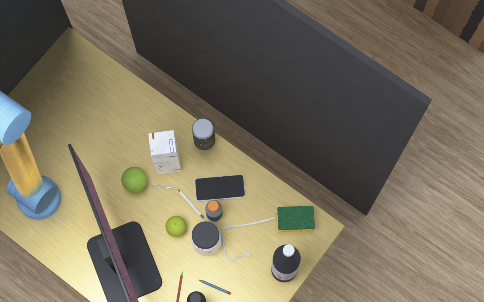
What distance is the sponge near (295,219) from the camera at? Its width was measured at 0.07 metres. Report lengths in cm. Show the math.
Real size = 7.0 cm, as given
Edge pixels: (295, 206), (296, 231)
Size in pixels = sqrt((296 - 295)^2 + (231 - 206)^2) = 25 px
Focal length ≈ 900 px
Depth = focal length * real size / size in pixels = 900 * 7.0 / 25 = 252.0 cm
